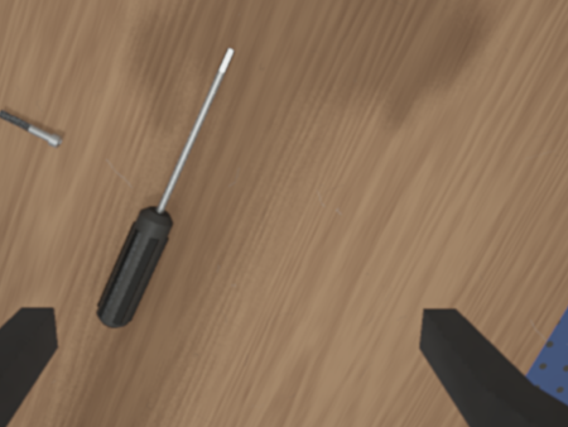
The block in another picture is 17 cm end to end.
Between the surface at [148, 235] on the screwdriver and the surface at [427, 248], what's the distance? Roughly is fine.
13 cm
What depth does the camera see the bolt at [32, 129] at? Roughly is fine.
19 cm
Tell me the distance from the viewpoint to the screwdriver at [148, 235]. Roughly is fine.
20 cm
